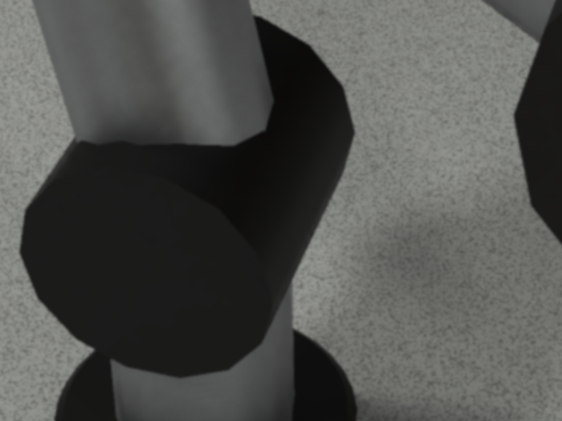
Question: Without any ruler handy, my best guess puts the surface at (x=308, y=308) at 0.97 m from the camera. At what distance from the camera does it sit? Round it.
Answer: 0.87 m

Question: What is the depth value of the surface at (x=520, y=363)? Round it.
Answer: 0.83 m

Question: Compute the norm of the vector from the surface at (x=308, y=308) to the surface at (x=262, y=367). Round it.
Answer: 0.15 m

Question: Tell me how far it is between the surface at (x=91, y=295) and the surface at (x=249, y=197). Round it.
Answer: 0.07 m

